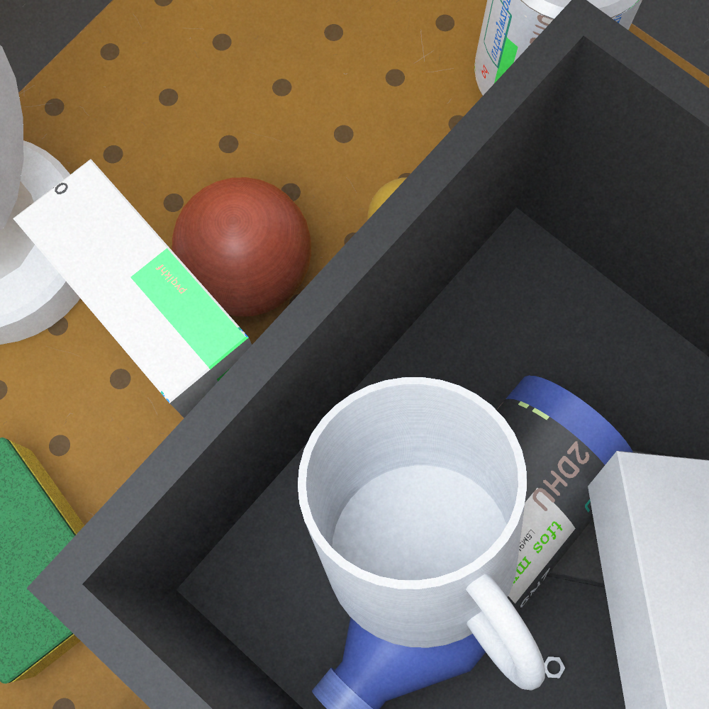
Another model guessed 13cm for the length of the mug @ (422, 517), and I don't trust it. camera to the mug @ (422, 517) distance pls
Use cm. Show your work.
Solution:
True size ≈ 11.1 cm
Edge pixels: (402, 378), (428, 647)
Size in the image = sqrt((428 - 402)^2 + (647 - 378)^2) = 270 px
Focal length ≈ 960 px
Distance from the camera = focal length * true size / size in the image = 960 * 11.1 / 270 = 39.5 cm
